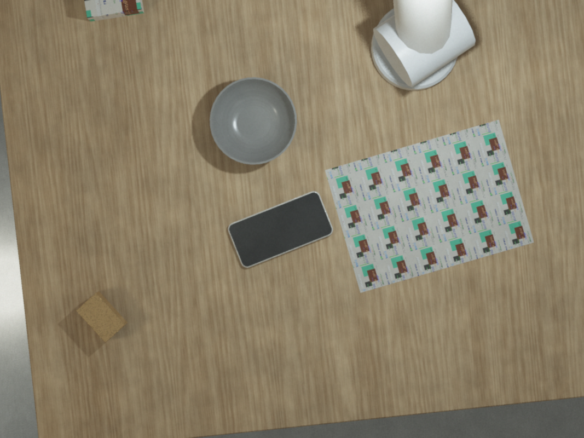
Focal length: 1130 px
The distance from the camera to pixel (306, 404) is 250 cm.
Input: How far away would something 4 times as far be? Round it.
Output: It works out to 1000 cm.
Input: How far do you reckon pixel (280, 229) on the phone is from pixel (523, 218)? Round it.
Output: From pixel (280, 229) on the phone to pixel (523, 218) it is 54 cm.
